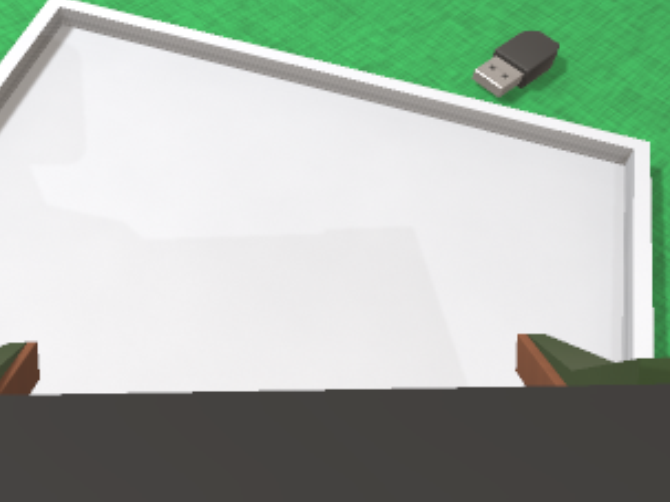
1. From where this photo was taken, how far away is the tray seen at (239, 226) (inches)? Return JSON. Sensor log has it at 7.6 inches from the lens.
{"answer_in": 7.6}
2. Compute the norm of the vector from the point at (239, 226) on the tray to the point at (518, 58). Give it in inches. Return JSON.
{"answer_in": 3.7}
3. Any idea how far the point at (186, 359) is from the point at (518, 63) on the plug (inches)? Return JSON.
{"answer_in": 4.9}
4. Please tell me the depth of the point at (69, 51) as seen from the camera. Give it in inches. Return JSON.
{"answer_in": 8.6}
